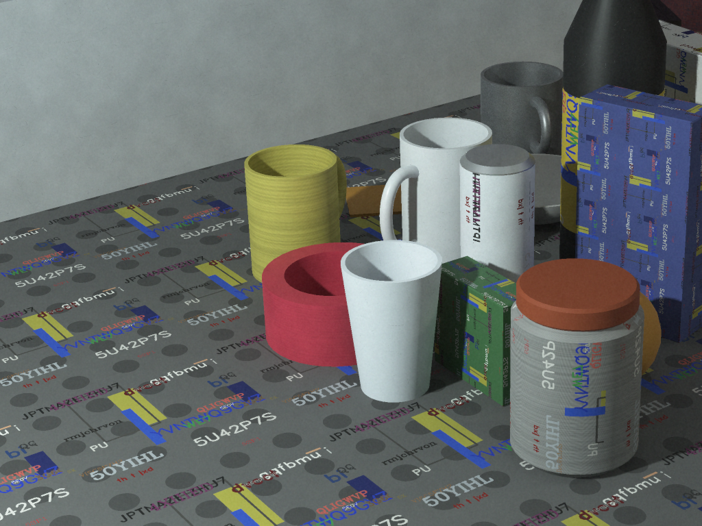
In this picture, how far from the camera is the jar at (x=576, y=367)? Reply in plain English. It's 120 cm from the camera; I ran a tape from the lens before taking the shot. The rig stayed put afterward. Depth: 120 cm.
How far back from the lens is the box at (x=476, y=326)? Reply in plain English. 136.2 cm from the camera.
